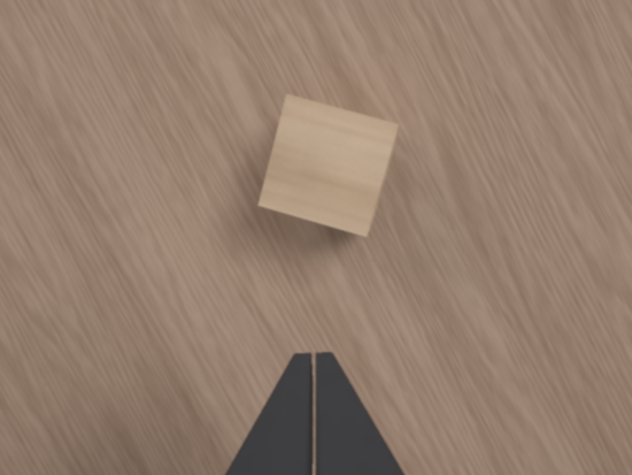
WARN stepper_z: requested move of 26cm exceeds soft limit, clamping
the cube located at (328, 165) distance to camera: 17.9cm
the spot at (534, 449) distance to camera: 22cm
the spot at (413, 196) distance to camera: 21.4cm
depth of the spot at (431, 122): 20.9cm
